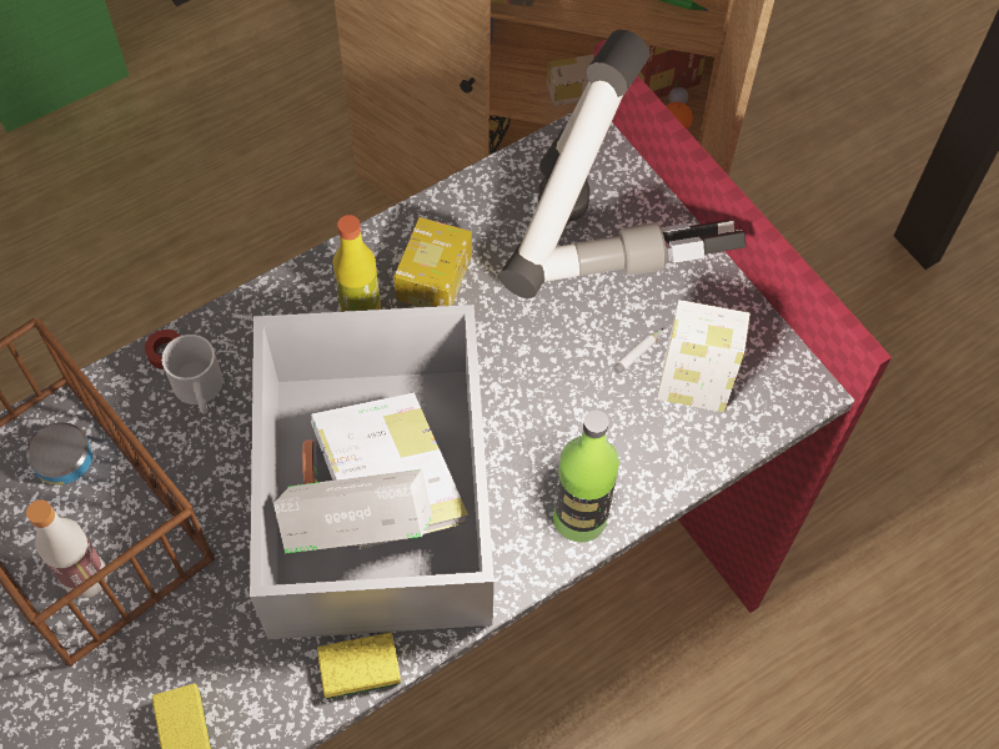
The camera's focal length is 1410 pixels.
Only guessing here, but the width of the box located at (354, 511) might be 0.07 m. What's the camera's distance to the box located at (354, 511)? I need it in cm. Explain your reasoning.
True span ~ 8.5 cm
Endpoints: (348, 478), (357, 544)
Span in pixels = sqrt((357 - 348)**2 + (544 - 478)**2) = 67 px
Depth = focal length * true span / span in pixels = 1410 * 8.5 / 67 = 178.9 cm
